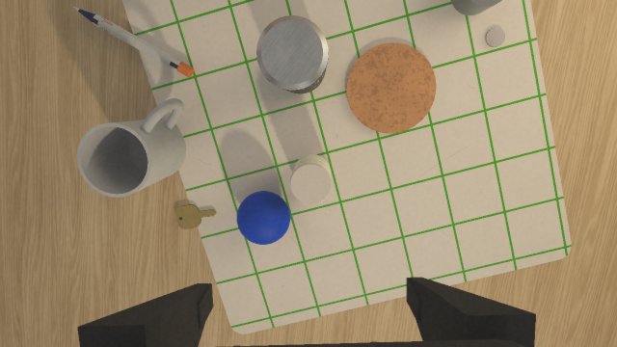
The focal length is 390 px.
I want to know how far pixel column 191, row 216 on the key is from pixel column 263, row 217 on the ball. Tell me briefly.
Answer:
About 104 mm, straight-line.
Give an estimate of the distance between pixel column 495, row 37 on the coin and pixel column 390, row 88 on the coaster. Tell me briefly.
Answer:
Looks like 117 mm.
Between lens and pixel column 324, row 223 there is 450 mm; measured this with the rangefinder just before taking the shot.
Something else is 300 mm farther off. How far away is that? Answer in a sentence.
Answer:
It works out to 750 mm.
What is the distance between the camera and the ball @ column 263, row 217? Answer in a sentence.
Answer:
That's 393 mm.
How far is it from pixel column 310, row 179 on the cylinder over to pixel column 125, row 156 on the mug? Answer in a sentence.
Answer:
It comes to 210 mm.
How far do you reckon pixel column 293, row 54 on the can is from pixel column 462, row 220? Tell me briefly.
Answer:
Straight line: 280 mm.
